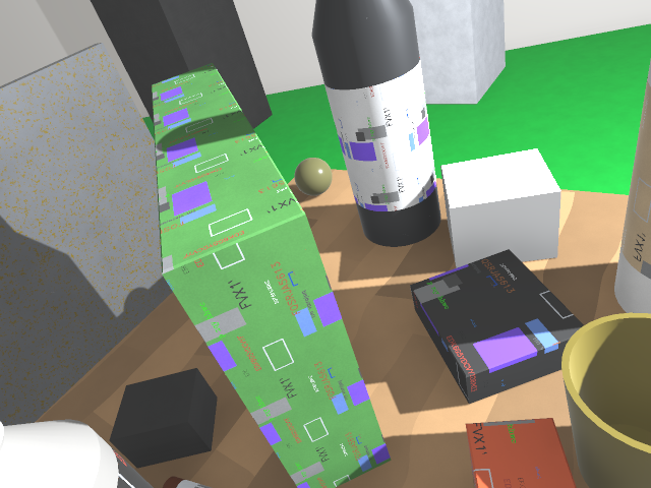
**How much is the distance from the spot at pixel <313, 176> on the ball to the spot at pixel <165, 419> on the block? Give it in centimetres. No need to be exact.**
29

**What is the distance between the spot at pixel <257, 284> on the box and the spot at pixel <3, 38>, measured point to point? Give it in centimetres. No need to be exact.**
407

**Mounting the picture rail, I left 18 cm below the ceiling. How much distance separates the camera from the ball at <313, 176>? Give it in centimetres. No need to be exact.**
50

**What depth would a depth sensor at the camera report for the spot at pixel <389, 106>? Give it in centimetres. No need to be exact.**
34

